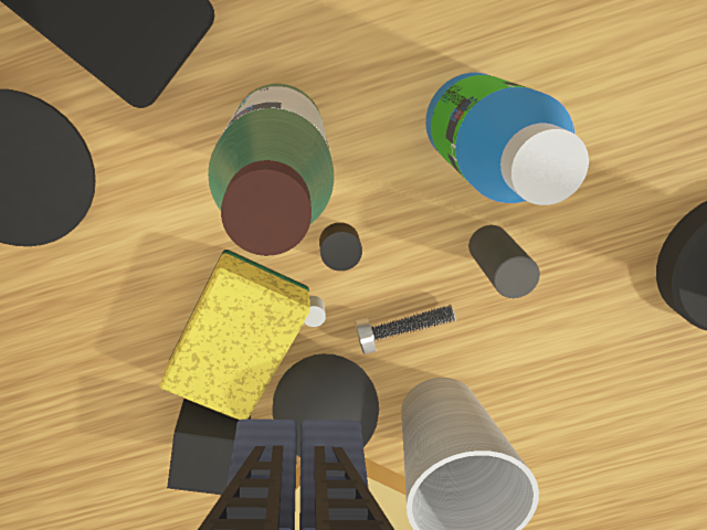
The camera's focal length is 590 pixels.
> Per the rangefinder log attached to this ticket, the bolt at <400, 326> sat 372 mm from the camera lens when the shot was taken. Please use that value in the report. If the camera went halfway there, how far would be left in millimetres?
Going by the figure you gave, it's 186 mm.
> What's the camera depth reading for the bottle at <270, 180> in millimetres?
Depth: 189 mm.
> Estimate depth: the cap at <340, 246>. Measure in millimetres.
The camera is 344 mm from the cap at <340, 246>.
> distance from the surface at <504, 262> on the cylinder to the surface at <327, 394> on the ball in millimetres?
123 mm
